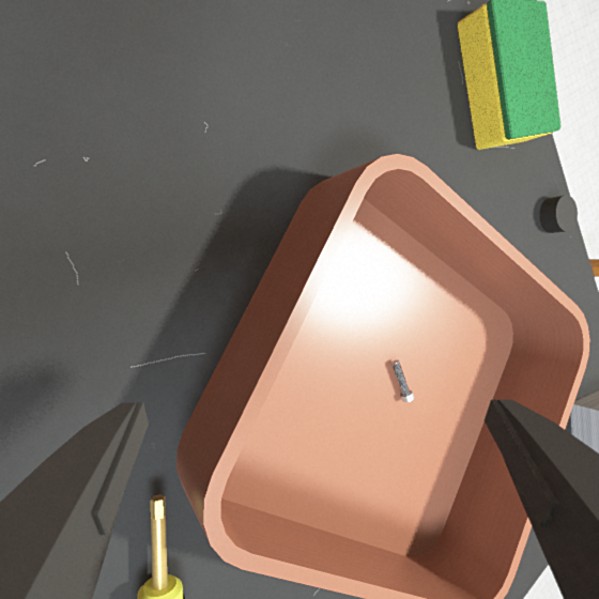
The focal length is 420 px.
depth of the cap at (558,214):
0.371m.
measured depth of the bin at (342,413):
0.291m.
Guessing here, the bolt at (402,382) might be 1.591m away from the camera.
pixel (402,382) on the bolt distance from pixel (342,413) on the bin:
0.051m.
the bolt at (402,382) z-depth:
0.305m.
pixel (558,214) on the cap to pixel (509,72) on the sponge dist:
0.134m.
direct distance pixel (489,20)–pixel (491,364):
0.263m.
